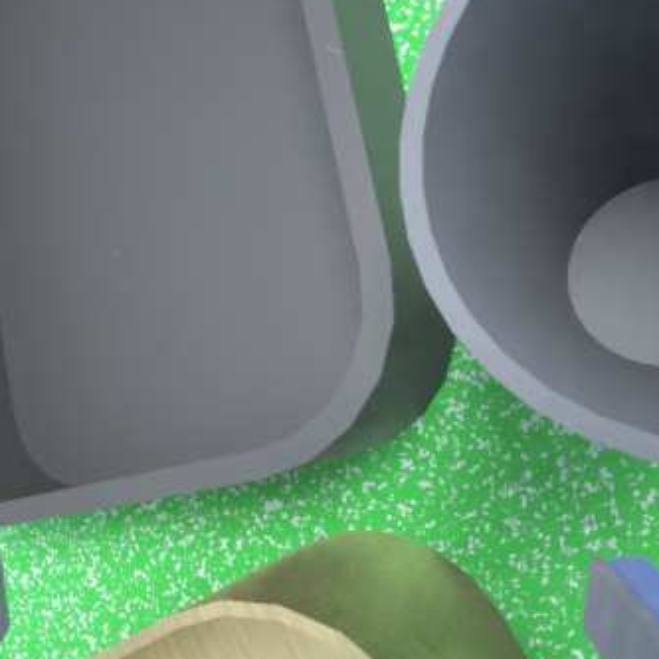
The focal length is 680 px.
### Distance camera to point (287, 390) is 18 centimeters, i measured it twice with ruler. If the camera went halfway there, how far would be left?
That would be 9 centimeters.

